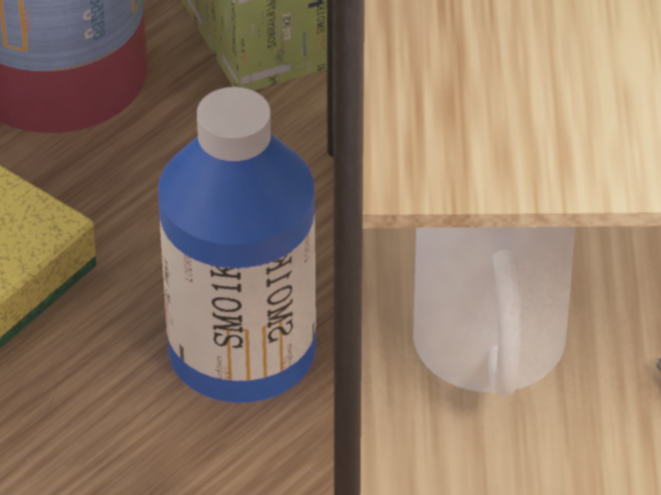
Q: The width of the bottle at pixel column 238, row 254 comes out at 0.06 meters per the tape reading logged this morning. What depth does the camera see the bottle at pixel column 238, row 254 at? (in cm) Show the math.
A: Real span: about 6.0 cm (as stated)
Endpoints: (162, 246), (315, 243)
Span in pixels = sqrt((315 - 162)^2 + (246 - 243)^2) = 153 px
Focal length: about 3090 px
Depth = focal length * real span / span in pixels = 3090 * 6.0 / 153 = 121.2 cm
